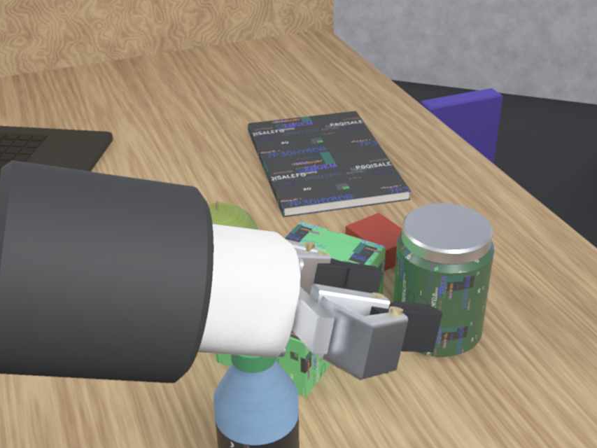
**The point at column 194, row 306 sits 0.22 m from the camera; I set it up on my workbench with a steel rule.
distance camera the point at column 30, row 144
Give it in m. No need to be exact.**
0.92

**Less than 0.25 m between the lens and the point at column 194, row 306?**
Yes.

